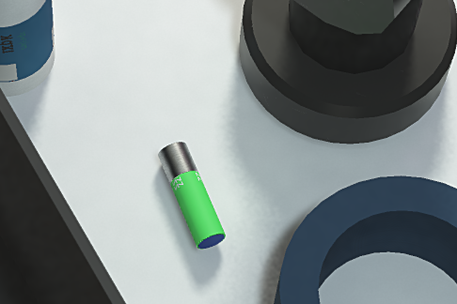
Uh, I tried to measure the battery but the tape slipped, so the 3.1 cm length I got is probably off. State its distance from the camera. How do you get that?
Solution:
Real size ~ 5.2 cm
Edges: (170, 145), (213, 245)
Size in the image = sqrt((213 - 170)**2 + (245 - 145)**2) = 109 px
Focal length ~ 1860 px
Depth = focal length * real size / size in the image = 1860 * 5.2 / 109 = 88.7 cm
